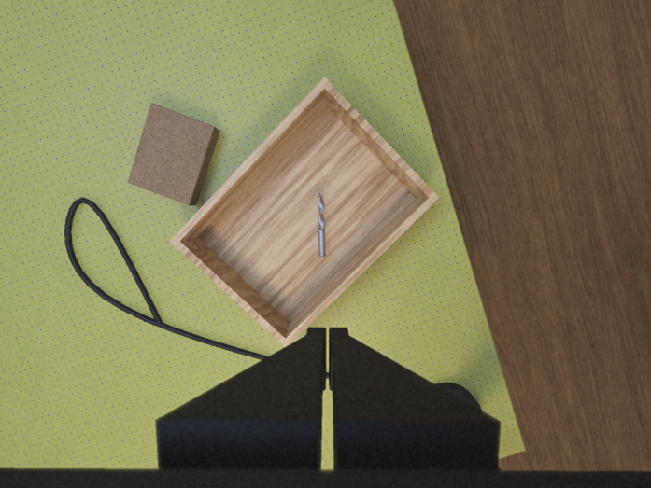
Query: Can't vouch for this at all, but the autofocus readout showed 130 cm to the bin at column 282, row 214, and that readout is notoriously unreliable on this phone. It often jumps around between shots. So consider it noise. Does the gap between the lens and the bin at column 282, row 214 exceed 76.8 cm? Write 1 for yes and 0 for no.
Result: 0
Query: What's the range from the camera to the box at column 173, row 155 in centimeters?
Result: Close to 36.4 cm.
